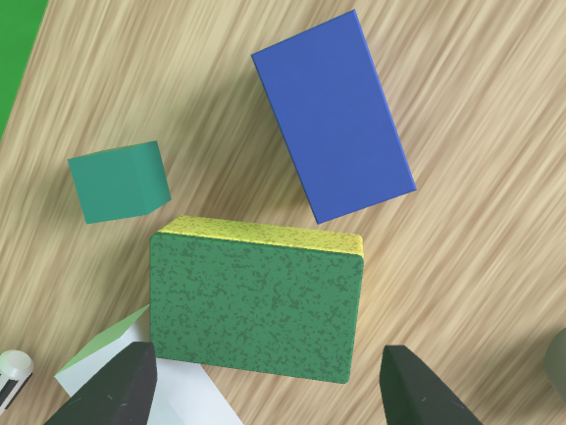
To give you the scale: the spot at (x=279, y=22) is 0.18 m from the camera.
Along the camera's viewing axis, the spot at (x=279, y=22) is 0.18 m out.
